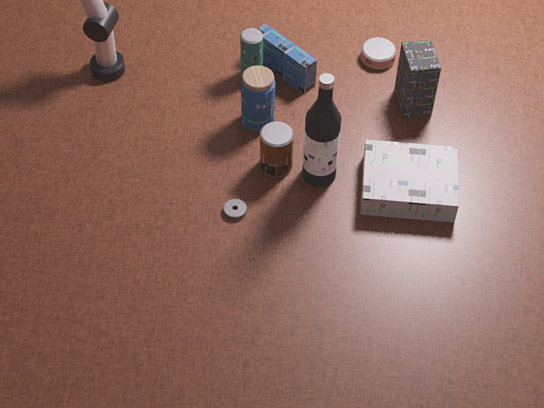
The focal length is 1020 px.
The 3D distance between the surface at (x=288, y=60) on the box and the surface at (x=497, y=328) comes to 81 centimeters.
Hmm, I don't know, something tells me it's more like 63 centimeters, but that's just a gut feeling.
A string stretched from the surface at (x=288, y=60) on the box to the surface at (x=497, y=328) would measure 81 centimeters.
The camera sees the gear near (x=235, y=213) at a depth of 220 centimeters.
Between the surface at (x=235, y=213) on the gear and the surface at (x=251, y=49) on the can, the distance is 42 centimeters.
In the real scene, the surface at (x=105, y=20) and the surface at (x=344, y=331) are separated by 90 centimeters, point to point.
